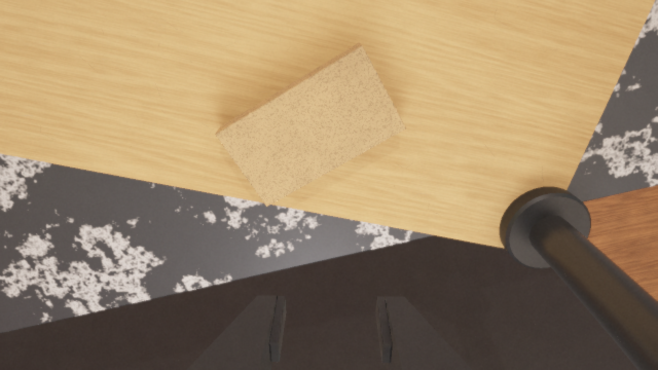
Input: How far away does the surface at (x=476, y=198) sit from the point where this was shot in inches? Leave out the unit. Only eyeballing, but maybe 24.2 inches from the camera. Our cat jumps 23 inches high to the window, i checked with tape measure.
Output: 18.3
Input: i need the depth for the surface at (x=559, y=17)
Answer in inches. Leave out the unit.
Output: 15.7
